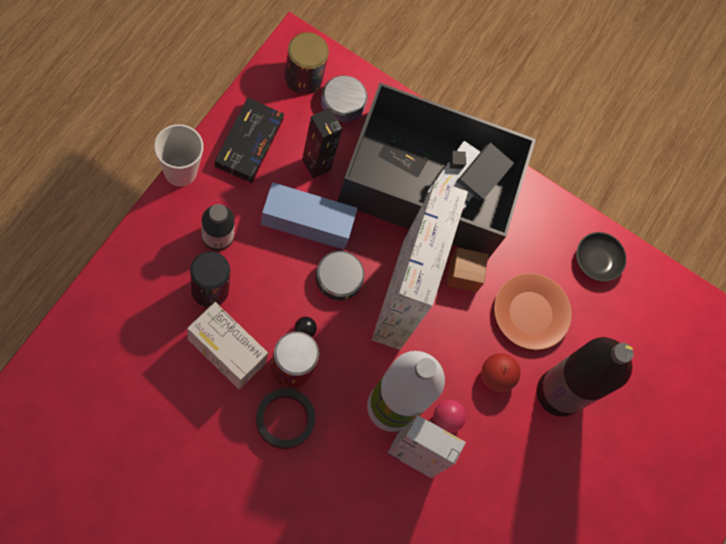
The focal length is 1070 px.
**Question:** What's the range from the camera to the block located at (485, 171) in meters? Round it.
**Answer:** 1.9 metres, roughly.

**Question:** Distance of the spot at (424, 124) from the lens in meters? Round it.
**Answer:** Around 2 metres.

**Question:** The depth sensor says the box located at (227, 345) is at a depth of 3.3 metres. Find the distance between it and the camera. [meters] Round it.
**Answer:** No need to estimate: it's 3.3 metres.

